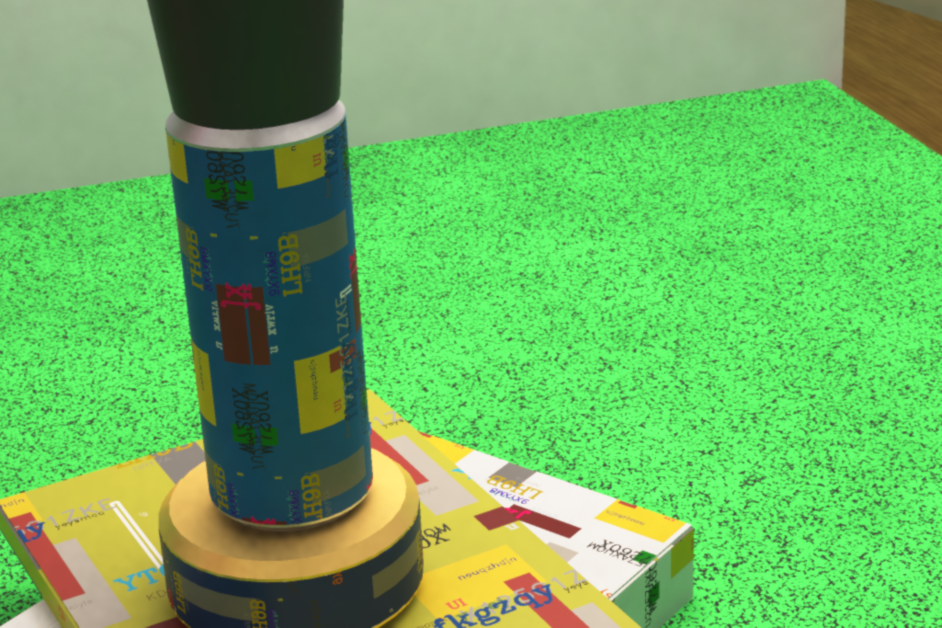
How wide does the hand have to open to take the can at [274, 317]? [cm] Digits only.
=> 5.1
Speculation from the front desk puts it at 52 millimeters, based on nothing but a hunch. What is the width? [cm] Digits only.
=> 5.1
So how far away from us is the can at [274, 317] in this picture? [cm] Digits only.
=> 54.5
